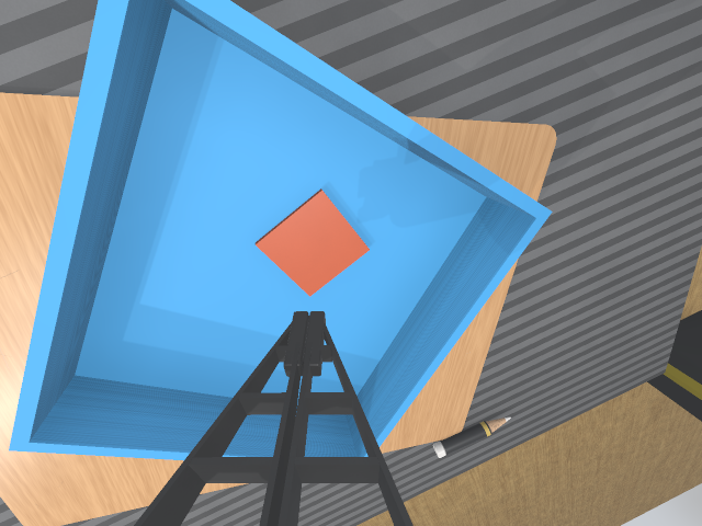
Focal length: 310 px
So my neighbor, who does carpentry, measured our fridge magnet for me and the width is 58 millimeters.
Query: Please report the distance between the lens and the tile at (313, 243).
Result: 180 millimeters
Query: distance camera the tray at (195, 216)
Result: 161 millimeters
